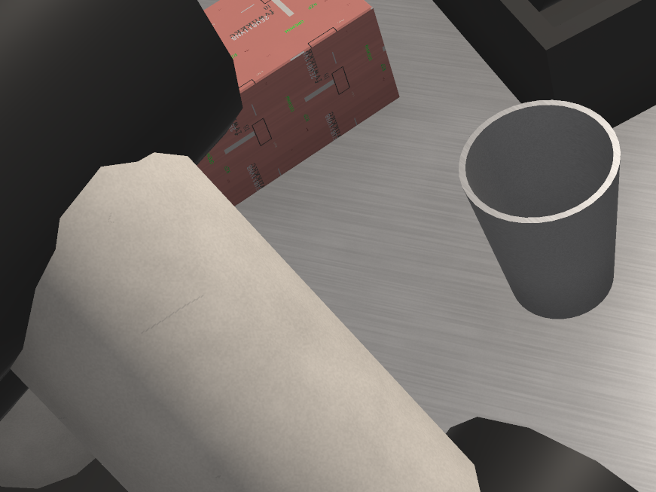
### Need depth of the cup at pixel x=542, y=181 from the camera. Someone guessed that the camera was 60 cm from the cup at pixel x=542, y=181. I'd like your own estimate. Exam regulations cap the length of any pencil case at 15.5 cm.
67.7 cm

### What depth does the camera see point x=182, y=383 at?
39.5 cm

